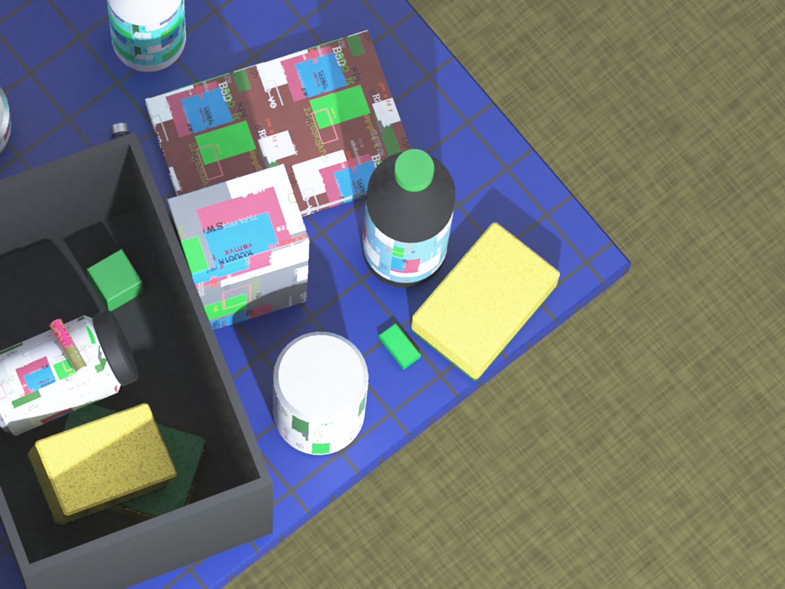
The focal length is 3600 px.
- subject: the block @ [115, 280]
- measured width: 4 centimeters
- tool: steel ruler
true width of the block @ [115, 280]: 4 centimeters
